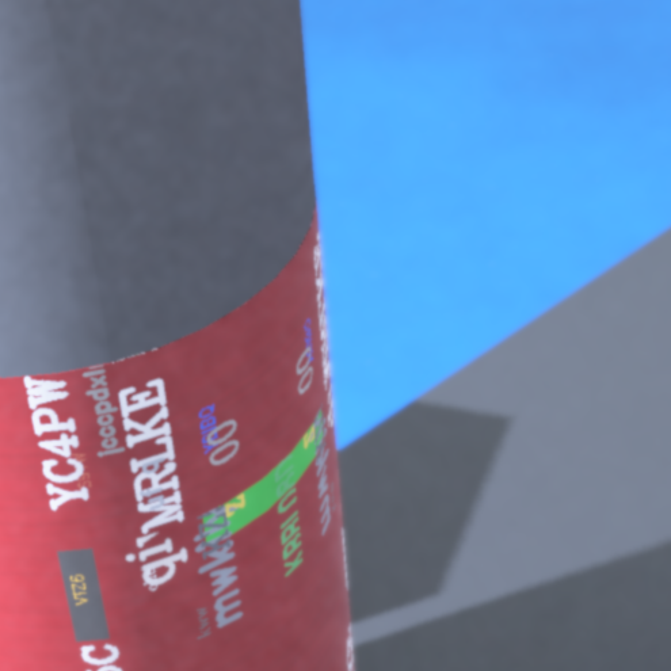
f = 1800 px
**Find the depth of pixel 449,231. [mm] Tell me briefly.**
The distance between the lens and pixel 449,231 is 1655 millimeters.

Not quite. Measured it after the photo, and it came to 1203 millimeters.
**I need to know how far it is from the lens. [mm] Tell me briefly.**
The z-distance from the camera to pixel 449,231 is 1203 millimeters.

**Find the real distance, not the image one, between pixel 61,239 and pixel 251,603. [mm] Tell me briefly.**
The vector from pixel 61,239 to pixel 251,603 has a length of 53 millimeters.

